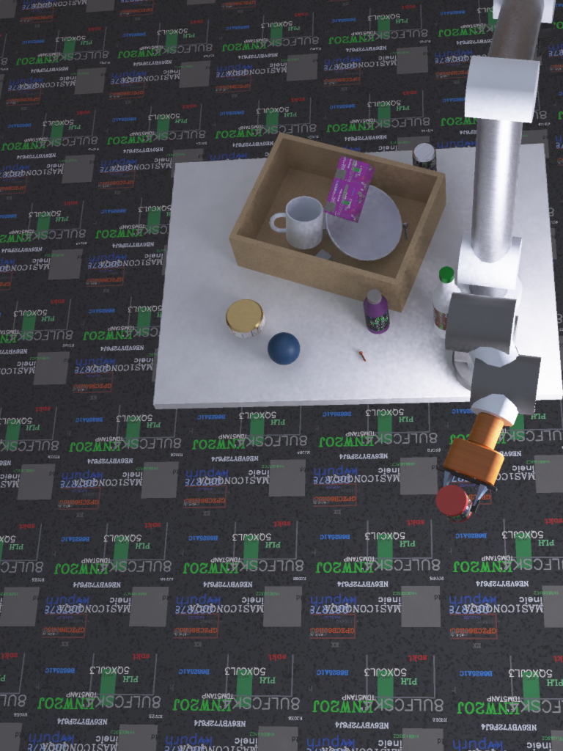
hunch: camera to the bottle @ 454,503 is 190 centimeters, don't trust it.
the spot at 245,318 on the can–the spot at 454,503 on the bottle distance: 76 centimeters
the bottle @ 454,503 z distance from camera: 207 centimeters
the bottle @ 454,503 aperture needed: 5 centimeters
